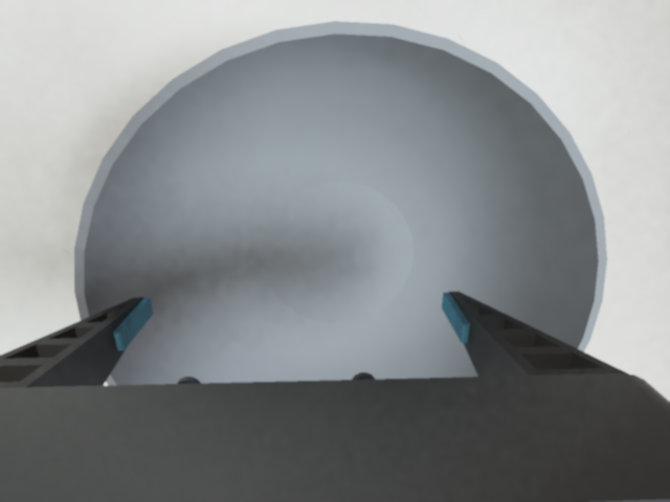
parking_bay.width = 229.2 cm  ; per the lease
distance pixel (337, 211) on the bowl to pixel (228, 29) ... 8.5 cm
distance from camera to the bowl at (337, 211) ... 18.2 cm
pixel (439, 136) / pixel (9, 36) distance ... 17.1 cm
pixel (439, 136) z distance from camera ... 15.4 cm
